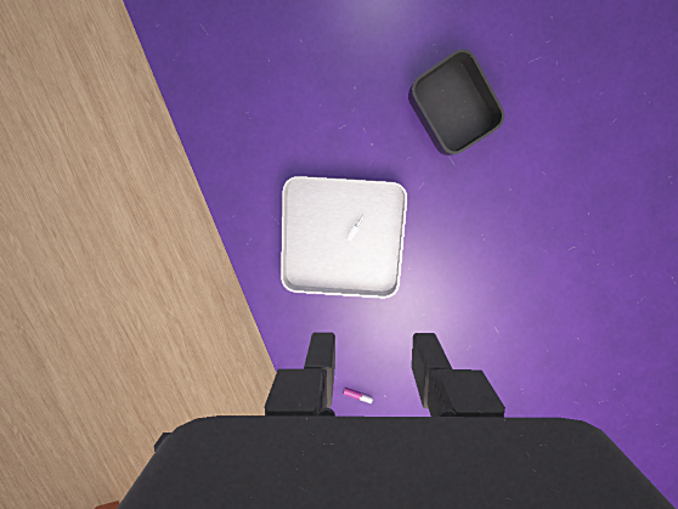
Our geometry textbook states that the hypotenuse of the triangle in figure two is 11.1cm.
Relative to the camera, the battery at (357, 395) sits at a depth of 50.5cm.
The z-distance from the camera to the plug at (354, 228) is 44.3cm.
